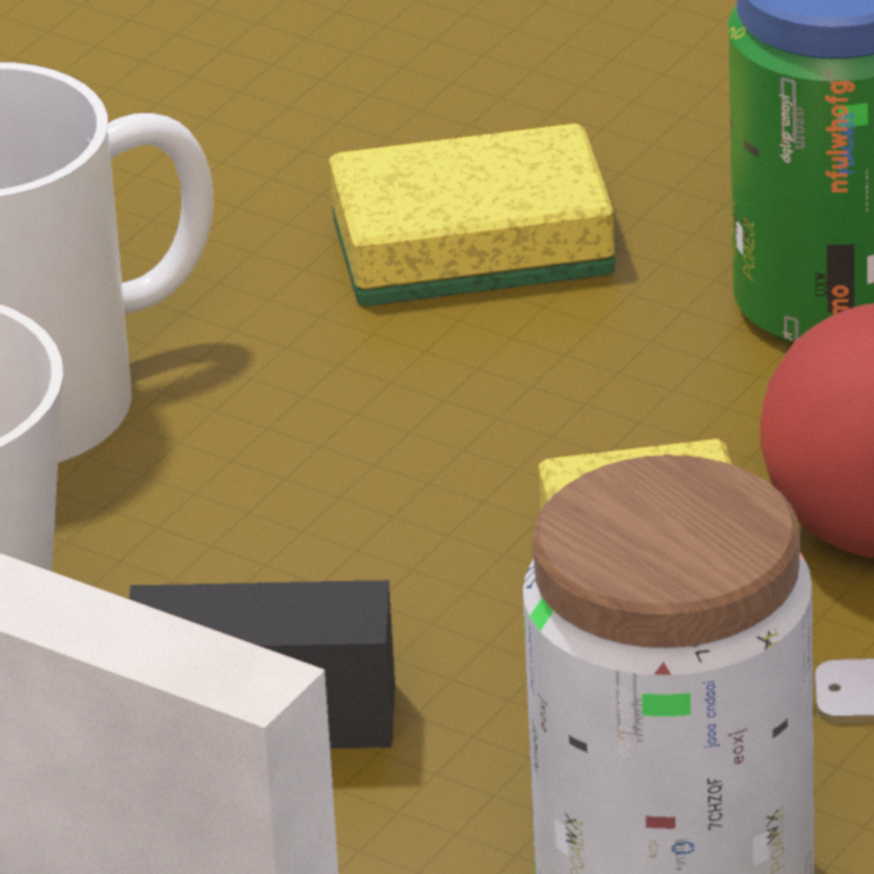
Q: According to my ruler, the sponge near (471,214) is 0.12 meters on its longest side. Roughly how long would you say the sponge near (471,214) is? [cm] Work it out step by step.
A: True size = 12.0 cm (as stated)
No estimate is needed, so the answer is 12.0 cm.
